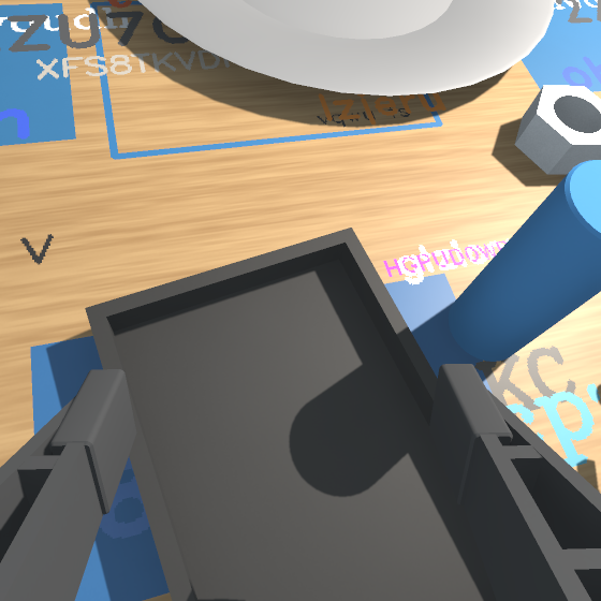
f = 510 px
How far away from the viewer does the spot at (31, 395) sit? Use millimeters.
roughly 169 mm

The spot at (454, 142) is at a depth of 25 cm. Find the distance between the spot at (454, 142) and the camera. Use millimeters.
250 mm

